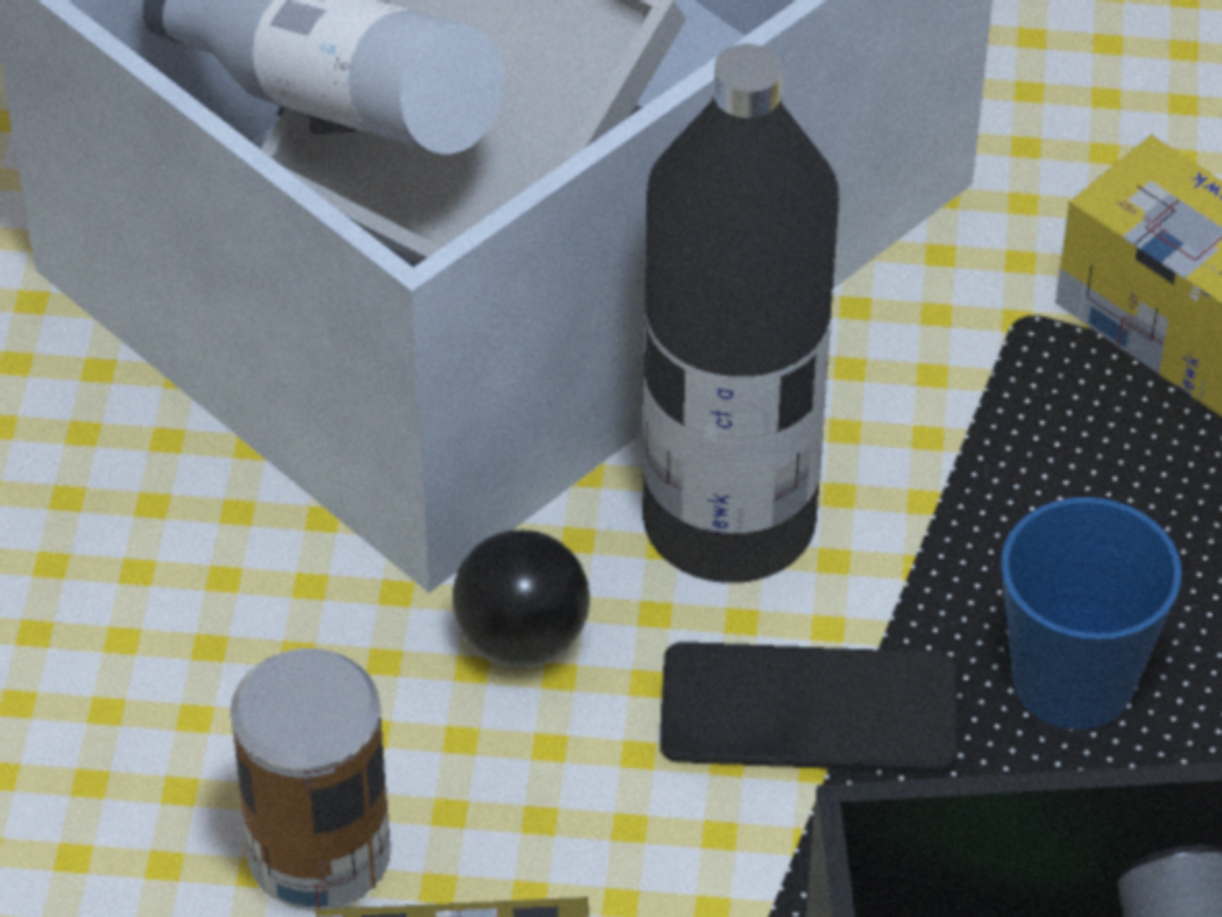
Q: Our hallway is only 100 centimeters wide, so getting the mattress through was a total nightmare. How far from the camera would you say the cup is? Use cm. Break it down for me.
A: Real span ≈ 8.2 cm
Edges: (1004, 577), (1155, 644)
Span in pixels = √((1155 − 1004)² + (644 − 577)²) = 165 px
Focal length ≈ 3910 px
Distance from the camera = focal length × real span ÷ span in pixels = 3910 × 8.2 ÷ 165 = 194.3 cm
